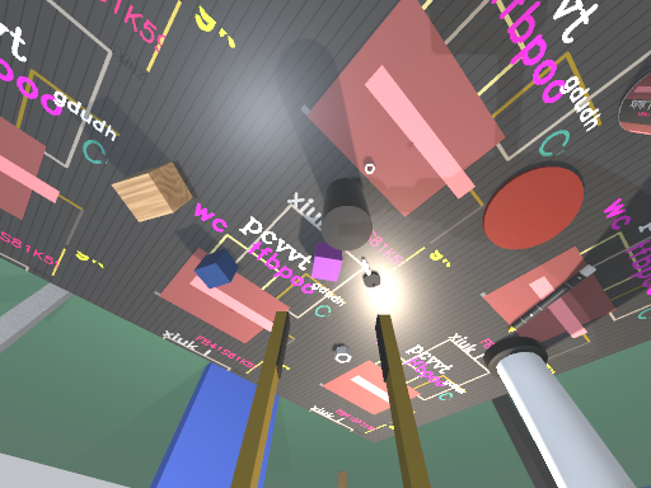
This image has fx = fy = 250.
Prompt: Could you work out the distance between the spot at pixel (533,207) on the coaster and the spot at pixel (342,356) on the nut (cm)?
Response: 35

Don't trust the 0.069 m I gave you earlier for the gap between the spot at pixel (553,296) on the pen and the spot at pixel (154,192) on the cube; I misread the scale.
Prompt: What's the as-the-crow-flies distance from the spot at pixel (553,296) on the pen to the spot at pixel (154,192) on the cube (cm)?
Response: 51

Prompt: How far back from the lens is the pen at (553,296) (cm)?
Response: 35

